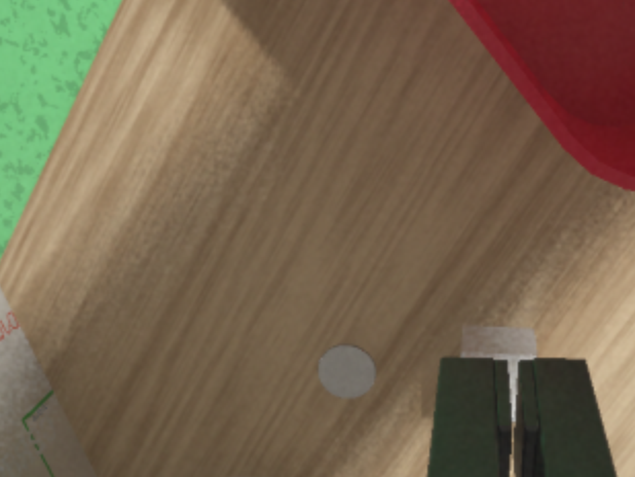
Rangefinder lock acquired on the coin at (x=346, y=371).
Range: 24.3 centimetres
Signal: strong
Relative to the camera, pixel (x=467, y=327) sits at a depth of 23.2 centimetres.
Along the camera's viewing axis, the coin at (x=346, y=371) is 24.3 centimetres out.
